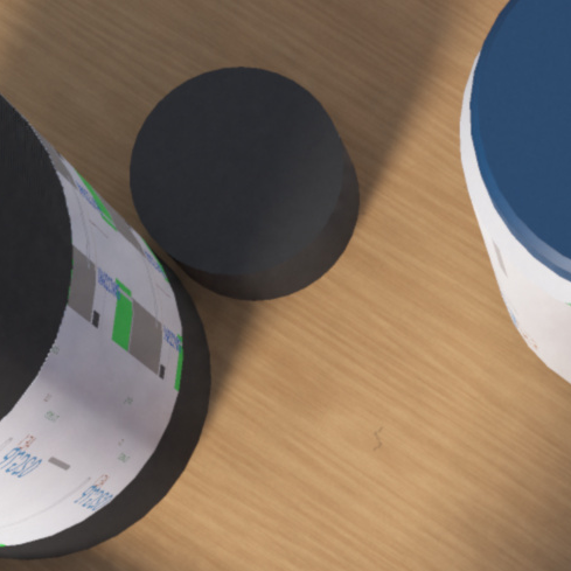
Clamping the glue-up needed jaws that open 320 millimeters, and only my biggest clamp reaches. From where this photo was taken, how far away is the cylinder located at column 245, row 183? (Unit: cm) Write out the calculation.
Real span ≈ 5.9 cm
Endpoints: (165, 96), (329, 268)
Span in pixels = √((329 − 165)² + (268 − 96)²) = 238 px
Focal length ≈ 2500 px
Depth = focal length × real span ÷ span in pixels = 2500 × 5.9 ÷ 238 = 62.0 cm
